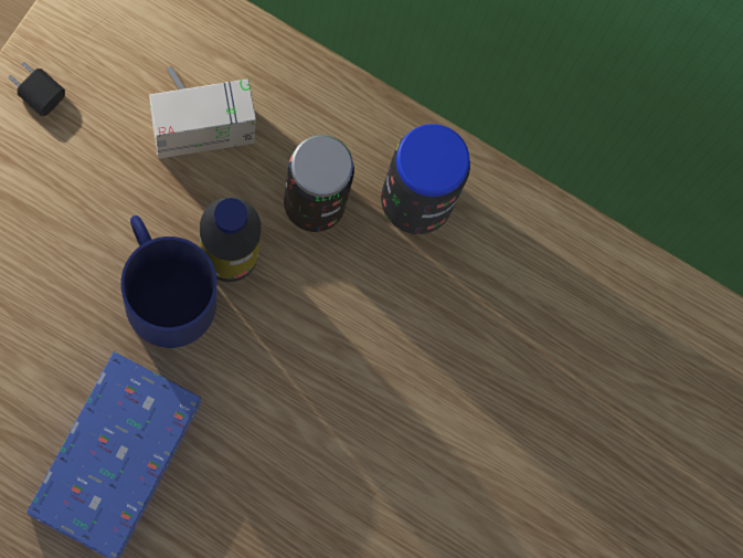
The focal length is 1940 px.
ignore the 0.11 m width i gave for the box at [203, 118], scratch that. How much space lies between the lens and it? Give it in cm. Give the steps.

Physical size ≈ 9.7 cm
Edge pixels: (154, 126), (254, 110)
Size in pixels = √((254 − 154)² + (126 − 110)²) = 101 px
Depth = focal length × physical size / size in pixels = 1940 × 9.7 / 101 = 186.3 cm
